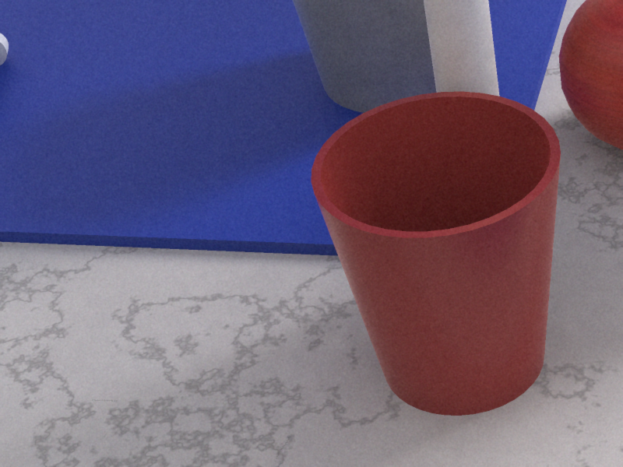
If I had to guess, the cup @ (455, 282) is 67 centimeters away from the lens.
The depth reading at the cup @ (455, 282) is 52 centimeters.
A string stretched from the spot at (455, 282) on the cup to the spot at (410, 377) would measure 5 centimeters.
